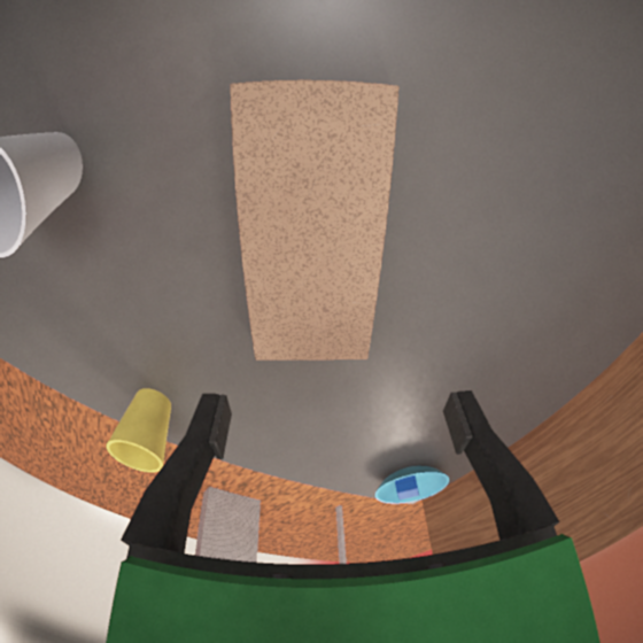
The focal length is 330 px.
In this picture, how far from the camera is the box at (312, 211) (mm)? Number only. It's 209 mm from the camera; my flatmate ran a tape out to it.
209
